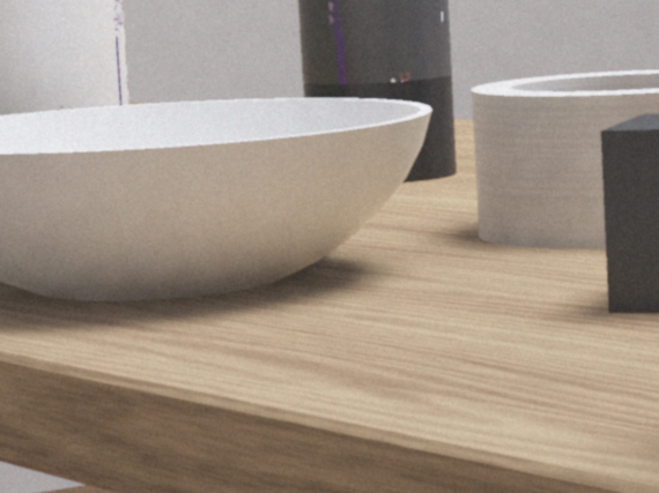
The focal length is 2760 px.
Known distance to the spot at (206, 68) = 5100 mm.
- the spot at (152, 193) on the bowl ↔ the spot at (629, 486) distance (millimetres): 317
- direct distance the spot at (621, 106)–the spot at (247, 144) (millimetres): 178
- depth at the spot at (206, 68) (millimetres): 5100
